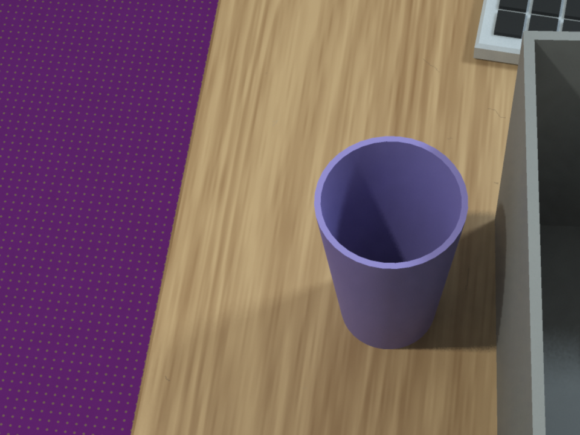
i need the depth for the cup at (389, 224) 0.761 m
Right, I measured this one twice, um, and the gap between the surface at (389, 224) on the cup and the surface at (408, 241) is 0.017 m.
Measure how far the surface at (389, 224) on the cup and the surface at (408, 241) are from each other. 0.017 m
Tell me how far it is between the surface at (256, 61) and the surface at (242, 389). 0.226 m
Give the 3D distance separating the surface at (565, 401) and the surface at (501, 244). 0.093 m
